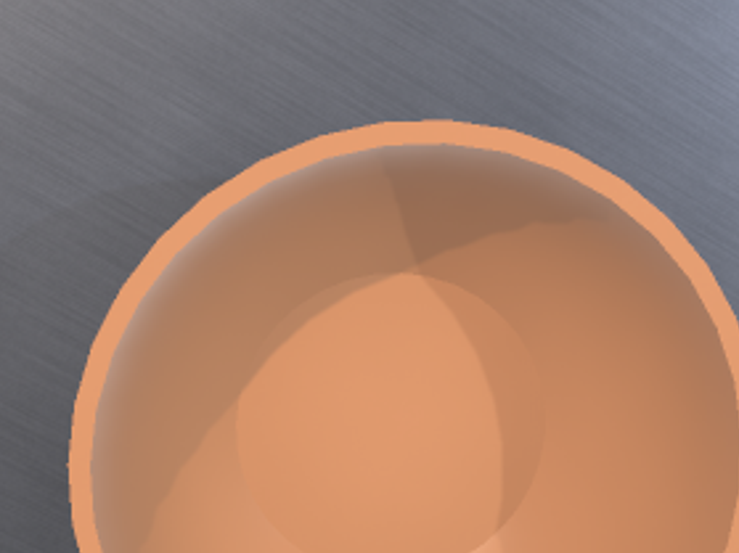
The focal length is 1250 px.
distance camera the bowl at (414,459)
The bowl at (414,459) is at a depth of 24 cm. 24 cm
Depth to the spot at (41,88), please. about 23 cm
